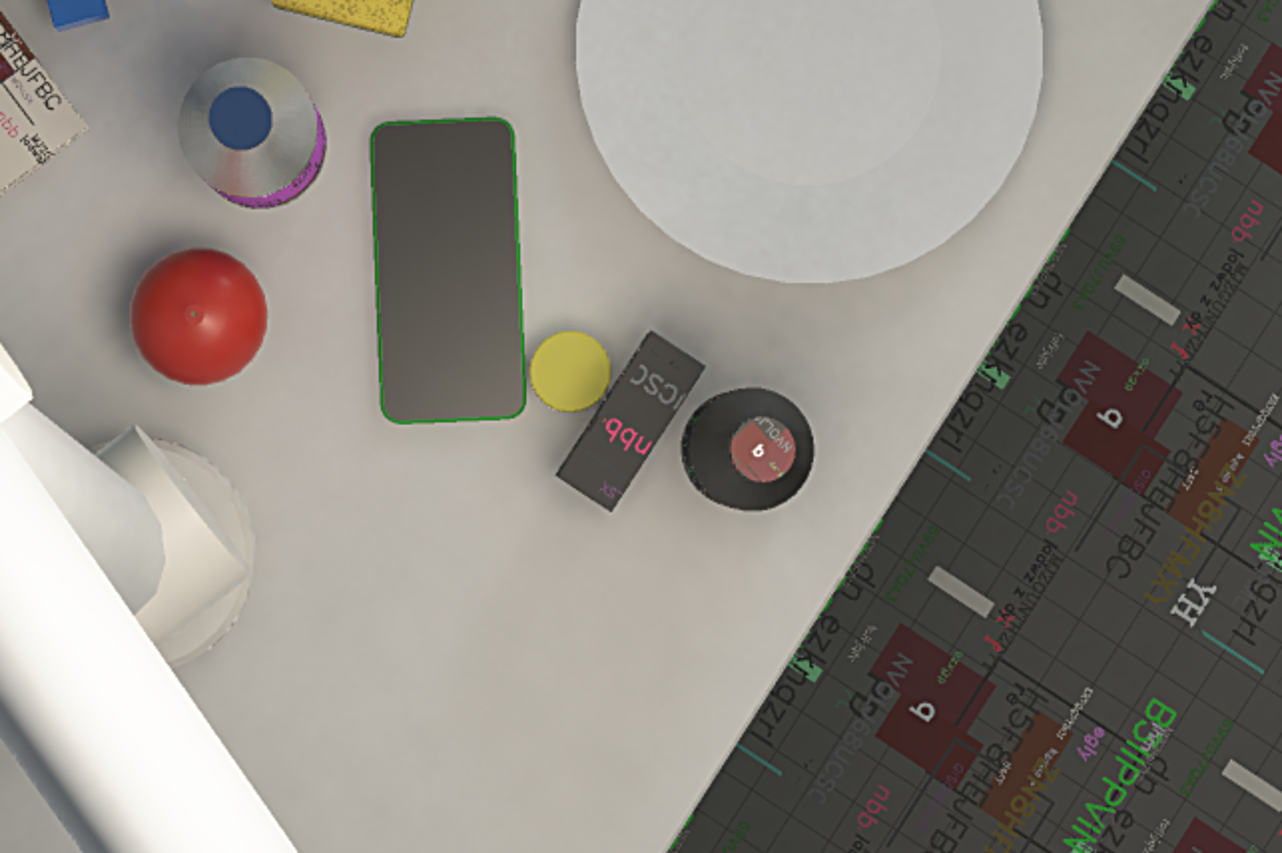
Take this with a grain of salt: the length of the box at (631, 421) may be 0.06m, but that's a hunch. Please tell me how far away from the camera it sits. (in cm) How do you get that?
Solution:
True span ≈ 8.7 cm
Edge pixels: (582, 494), (677, 348)
Span in pixels = sqrt((677 - 582)^2 + (494 - 348)^2) = 174 px
Focal length ≈ 4720 px
Depth = focal length * true span / span in pixels = 4720 * 8.7 / 174 = 236.0 cm
